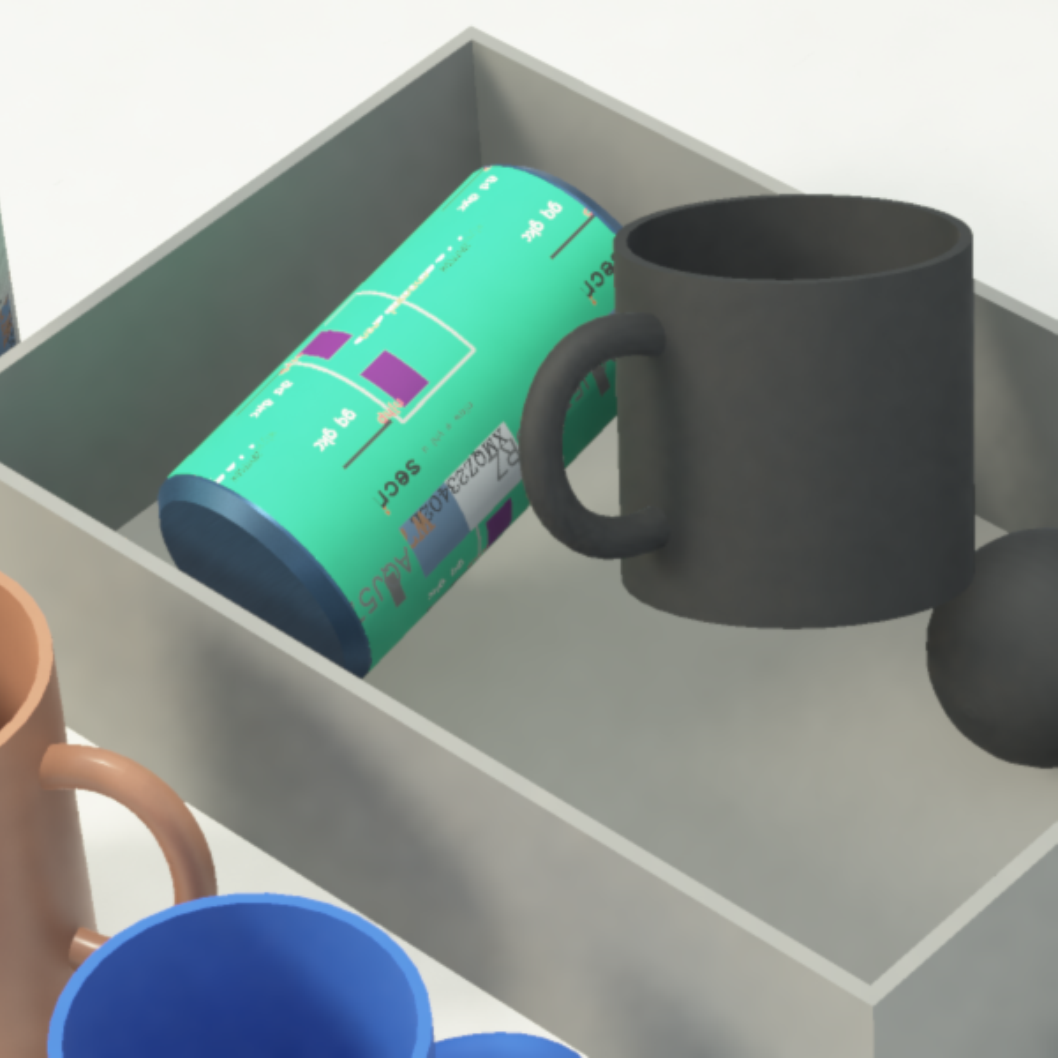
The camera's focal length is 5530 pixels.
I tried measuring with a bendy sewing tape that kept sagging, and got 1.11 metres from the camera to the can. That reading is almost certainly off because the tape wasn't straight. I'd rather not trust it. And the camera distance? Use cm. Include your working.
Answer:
True size ≈ 6.5 cm
Opposite edges: (325, 322), (518, 515)
Size in pixels = √((518 − 325)² + (515 − 322)²) = 273 px
Distance = focal length × true size ÷ size in pixels = 5530 × 6.5 ÷ 273 = 131.7 cm
